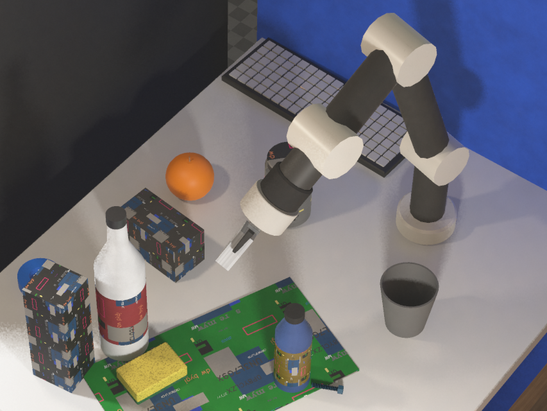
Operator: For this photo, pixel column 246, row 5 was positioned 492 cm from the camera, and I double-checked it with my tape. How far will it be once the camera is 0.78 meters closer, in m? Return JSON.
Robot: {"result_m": 4.14}
